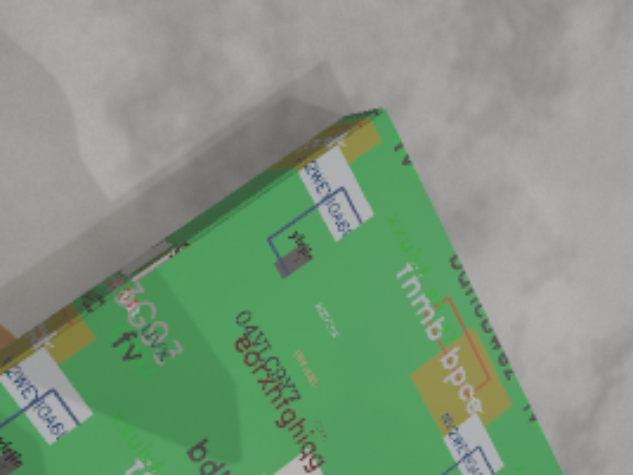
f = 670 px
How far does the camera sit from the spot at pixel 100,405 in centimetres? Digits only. 15
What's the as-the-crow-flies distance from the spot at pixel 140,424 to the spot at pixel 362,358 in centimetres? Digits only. 6
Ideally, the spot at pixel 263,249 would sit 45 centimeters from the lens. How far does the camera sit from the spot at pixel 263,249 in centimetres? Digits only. 17
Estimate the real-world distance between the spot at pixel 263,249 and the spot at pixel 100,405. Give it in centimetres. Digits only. 6
